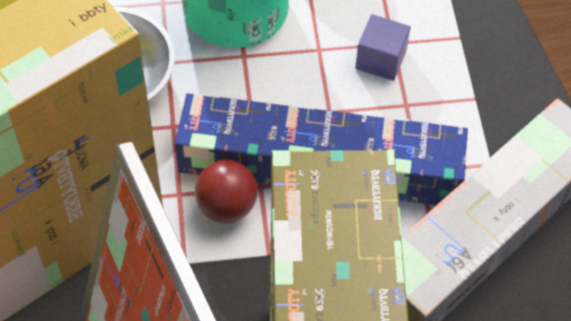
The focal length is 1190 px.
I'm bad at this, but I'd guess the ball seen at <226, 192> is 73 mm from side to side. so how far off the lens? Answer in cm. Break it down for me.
Actual size ≈ 4.1 cm
Endpoints: (195, 191), (256, 191)
Size in pixels = 256 − 195 = 61 px
Distance = focal length × actual size ÷ size in pixels = 1190 × 4.1 ÷ 61 = 80.0 cm
